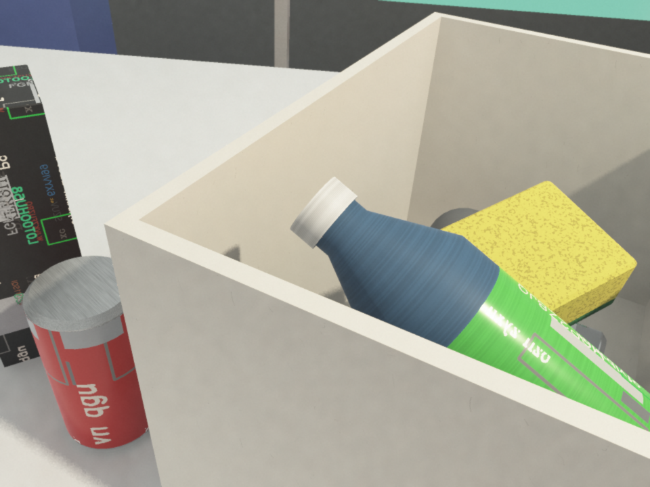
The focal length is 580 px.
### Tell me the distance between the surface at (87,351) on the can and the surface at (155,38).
3542 millimetres.

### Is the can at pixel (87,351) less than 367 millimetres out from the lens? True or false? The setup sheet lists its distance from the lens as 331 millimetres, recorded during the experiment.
True.

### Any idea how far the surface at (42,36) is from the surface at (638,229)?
2335 millimetres.

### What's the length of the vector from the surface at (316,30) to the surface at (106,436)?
3725 millimetres.

